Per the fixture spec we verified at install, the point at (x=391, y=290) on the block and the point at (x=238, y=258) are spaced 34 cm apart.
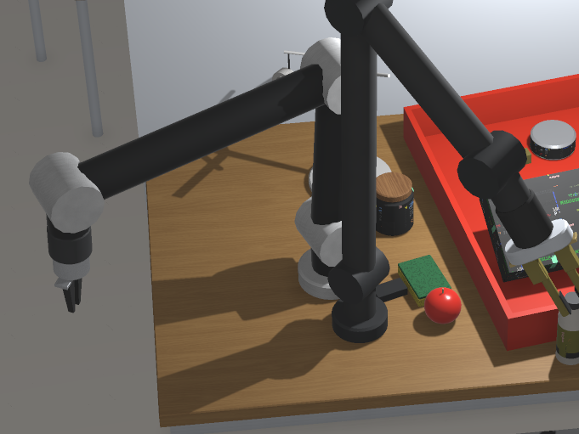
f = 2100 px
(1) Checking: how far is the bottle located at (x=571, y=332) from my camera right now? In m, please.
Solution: 4.05 meters
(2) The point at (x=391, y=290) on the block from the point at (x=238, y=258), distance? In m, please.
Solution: 0.34 meters
